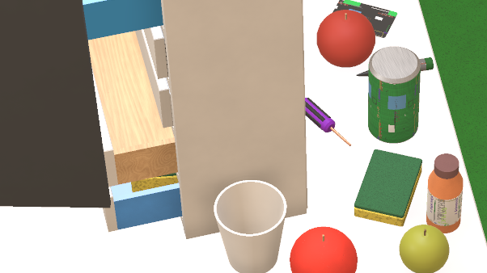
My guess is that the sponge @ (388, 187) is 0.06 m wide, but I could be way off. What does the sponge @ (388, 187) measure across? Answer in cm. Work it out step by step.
Depth ≈ 229.7 cm
Opposite edges: (363, 179), (412, 195)
Apparent size = √((412 - 363)² + (195 - 179)²) = 52 px
Focal length ≈ 1820 px
Actual size = depth · apparent size / focal length = 229.7 · 52 / 1820 = 6.6 cm
